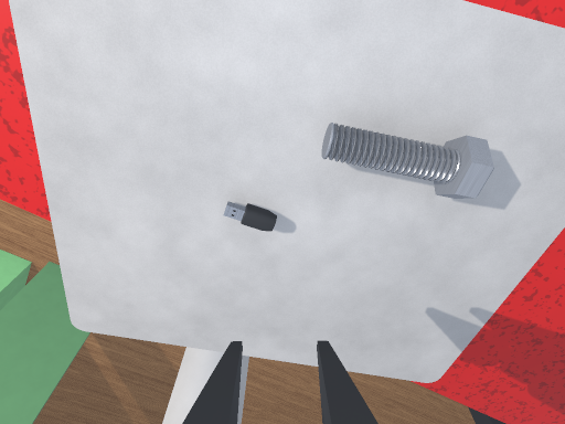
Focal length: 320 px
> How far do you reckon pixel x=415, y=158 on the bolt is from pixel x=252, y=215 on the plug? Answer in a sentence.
I get 3.9 inches.
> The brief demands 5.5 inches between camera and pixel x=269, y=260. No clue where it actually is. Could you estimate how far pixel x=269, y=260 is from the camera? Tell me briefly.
Close to 9.1 inches.
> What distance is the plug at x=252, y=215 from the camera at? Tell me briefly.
Close to 7.8 inches.
